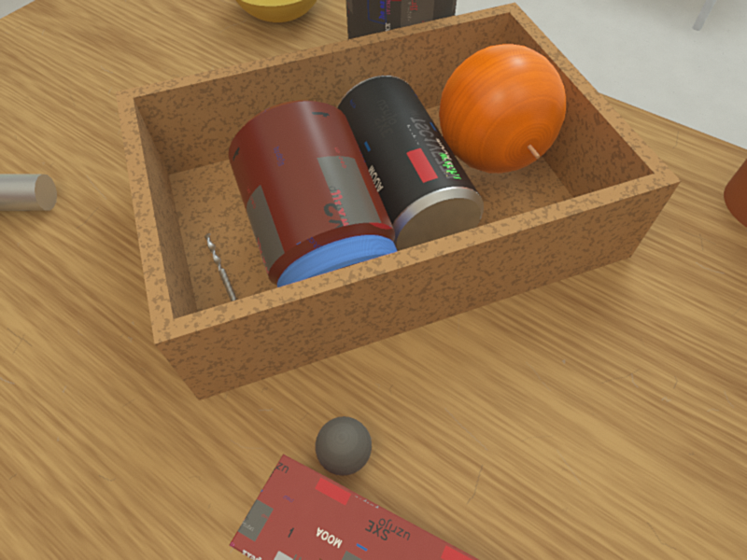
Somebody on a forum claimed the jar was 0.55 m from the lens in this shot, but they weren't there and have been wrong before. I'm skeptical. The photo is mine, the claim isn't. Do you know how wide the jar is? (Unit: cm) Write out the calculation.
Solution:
Distance from the camera ≈ 31.2 cm
Endpoints: (245, 208), (367, 168)
Size in pixels = √((367 − 245)² + (208 − 168)²) = 128 px
Focal length ≈ 540 px
Physical size = distance from the camera × size in pixels / focal length = 31.2 × 128 / 540 = 7.4 cm
